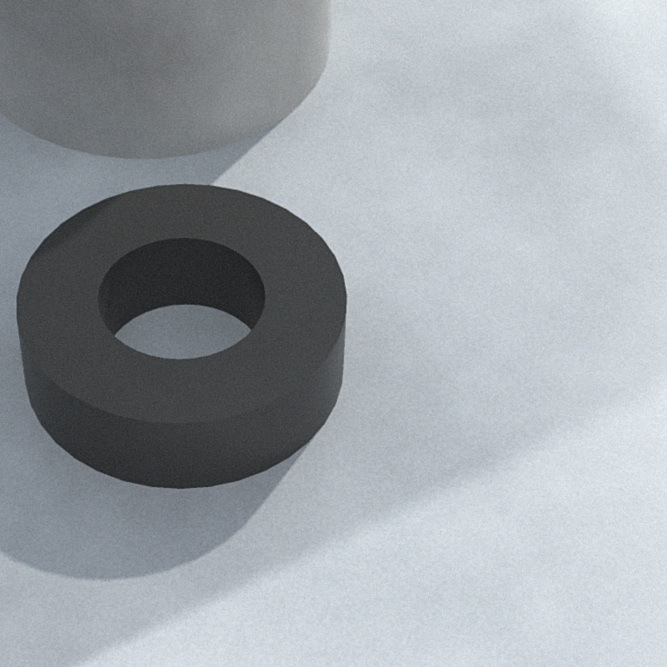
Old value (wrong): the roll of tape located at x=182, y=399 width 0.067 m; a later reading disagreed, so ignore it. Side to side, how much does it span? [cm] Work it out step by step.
Depth ≈ 36.1 cm
Edge pixels: (19, 336), (344, 336)
Size in pixels = 344 - 19 = 325 px
Focal length ≈ 1930 px
Physical size = depth * size in pixels / focal length = 36.1 * 325 / 1930 = 6.1 cm
